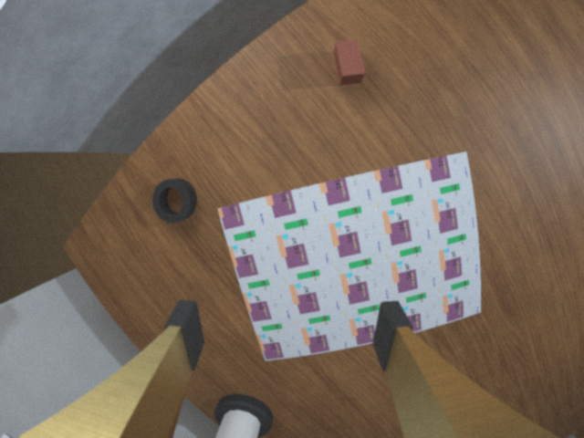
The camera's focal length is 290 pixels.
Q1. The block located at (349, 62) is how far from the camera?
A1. 258 millimeters

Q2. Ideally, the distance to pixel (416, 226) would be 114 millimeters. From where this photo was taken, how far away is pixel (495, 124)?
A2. 282 millimeters

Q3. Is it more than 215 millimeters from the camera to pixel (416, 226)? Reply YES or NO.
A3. YES

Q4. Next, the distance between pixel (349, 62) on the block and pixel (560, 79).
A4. 323 millimeters

